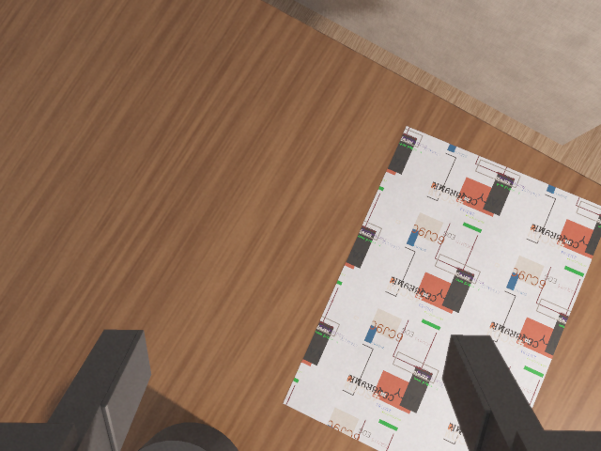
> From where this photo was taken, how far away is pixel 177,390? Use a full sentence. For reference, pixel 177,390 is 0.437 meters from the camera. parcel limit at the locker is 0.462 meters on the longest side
Seen from the camera, pixel 177,390 lies at a depth of 0.437 meters.
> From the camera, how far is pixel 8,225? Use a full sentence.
Along the camera's viewing axis, pixel 8,225 is 0.466 meters out.
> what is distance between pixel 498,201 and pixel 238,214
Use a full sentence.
Taking depth into account, pixel 498,201 and pixel 238,214 are 0.256 meters apart.
